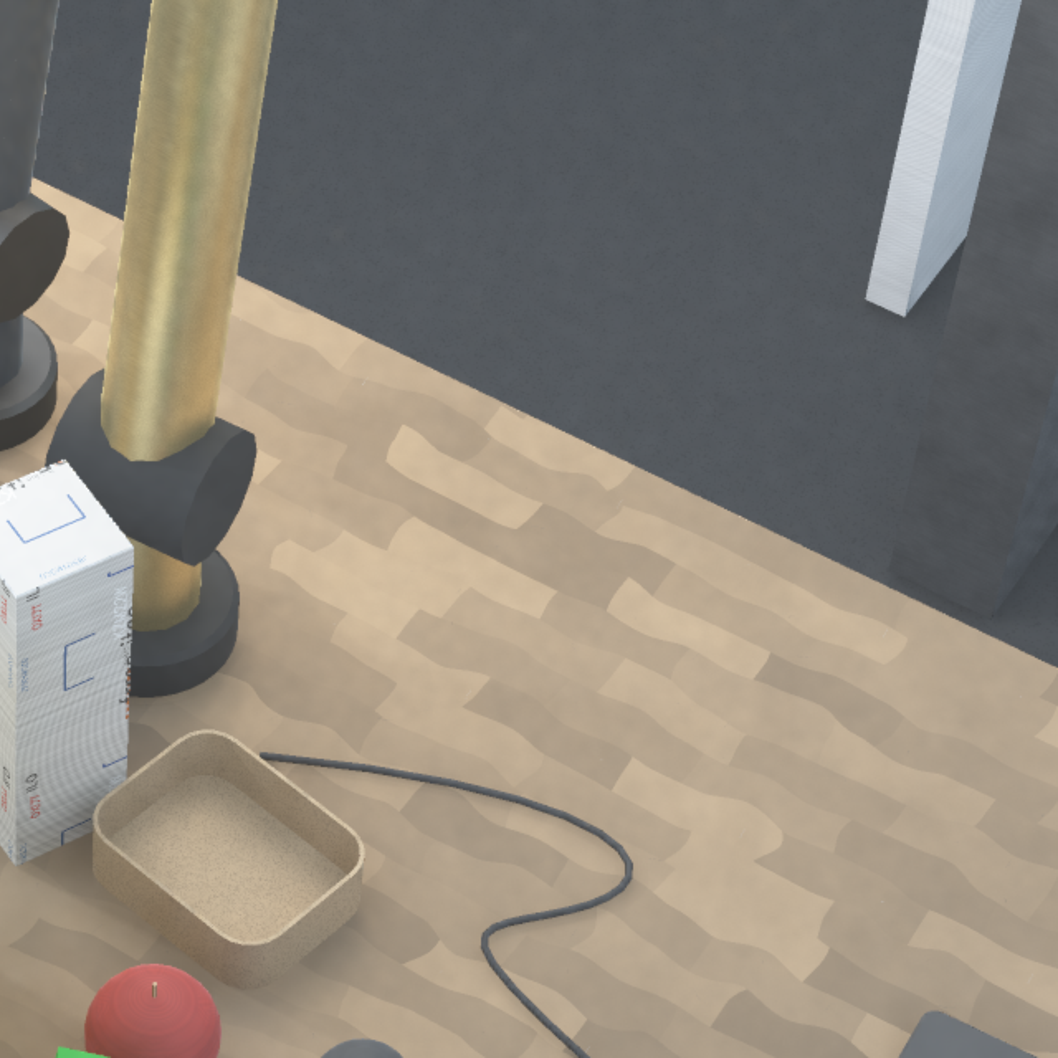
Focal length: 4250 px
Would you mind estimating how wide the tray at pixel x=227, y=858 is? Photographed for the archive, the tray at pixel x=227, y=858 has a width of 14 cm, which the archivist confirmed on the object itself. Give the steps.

Physical size = 14.0 cm (as stated)
Answer: 14.0 cm
